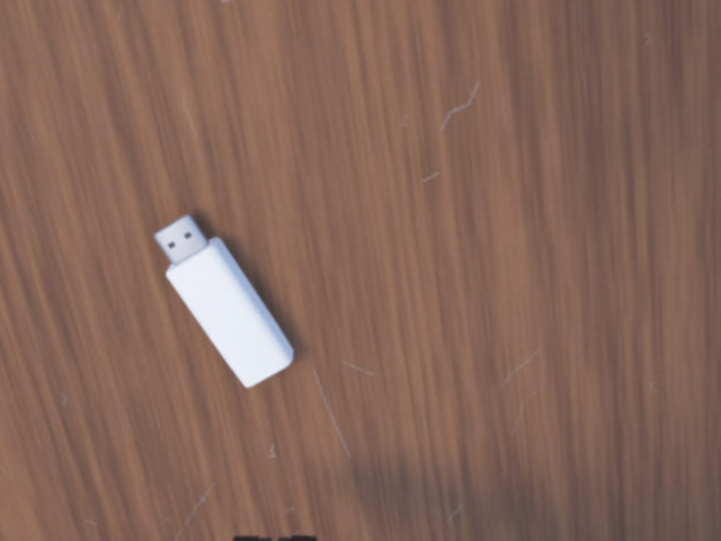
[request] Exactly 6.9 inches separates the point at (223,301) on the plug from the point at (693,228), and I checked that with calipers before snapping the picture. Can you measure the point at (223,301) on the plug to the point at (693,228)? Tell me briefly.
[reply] Using the given value, 6.9 inches.
